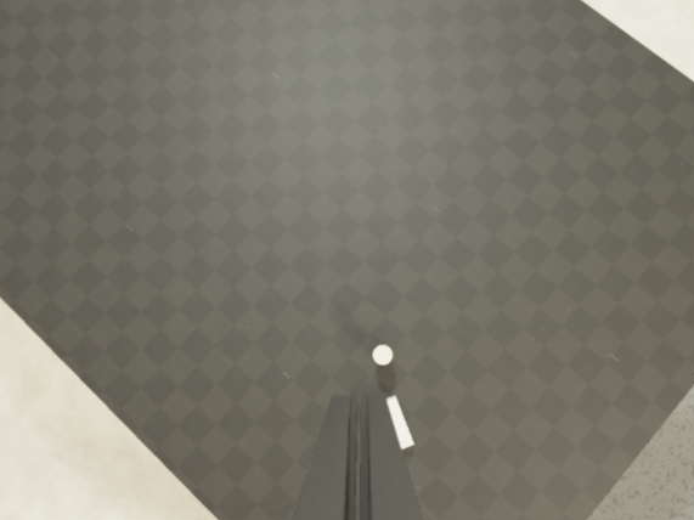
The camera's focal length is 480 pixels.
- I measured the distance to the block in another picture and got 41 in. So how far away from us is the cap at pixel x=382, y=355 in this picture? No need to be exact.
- ~14 in
